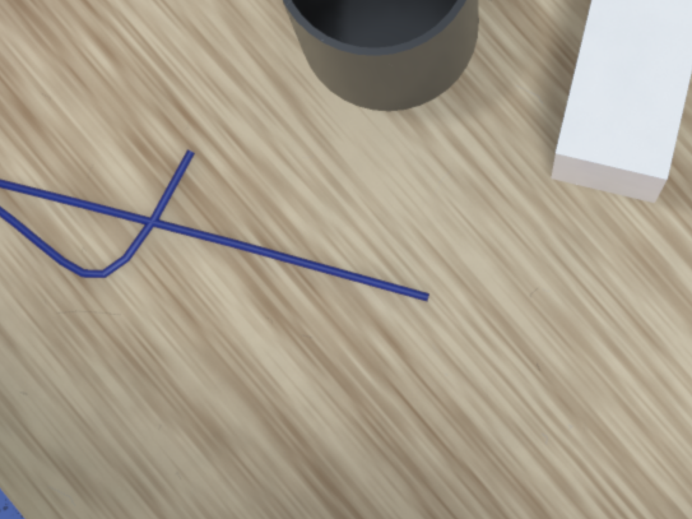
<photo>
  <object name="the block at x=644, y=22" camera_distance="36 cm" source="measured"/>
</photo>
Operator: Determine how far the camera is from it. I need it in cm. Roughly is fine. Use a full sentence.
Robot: Relative to the camera, the block at x=644, y=22 sits at a depth of 36 cm.
